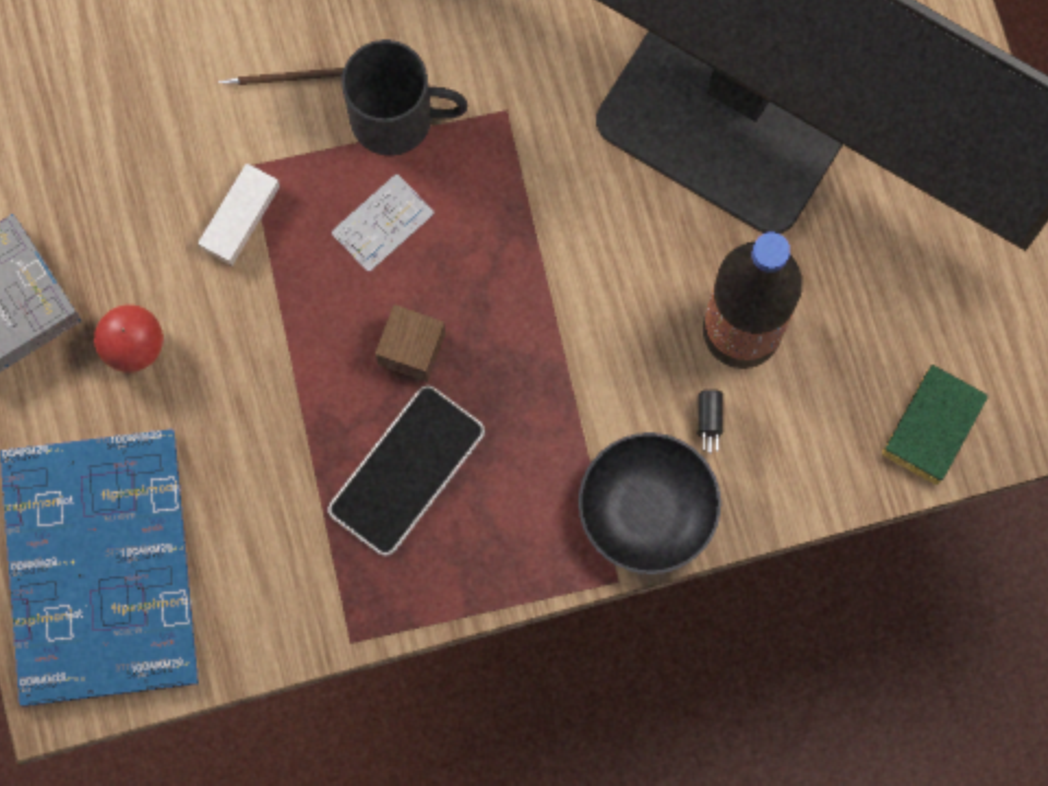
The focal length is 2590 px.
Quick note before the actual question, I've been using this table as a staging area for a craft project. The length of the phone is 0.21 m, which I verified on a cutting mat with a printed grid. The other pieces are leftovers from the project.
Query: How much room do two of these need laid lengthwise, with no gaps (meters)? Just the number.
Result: 0.42
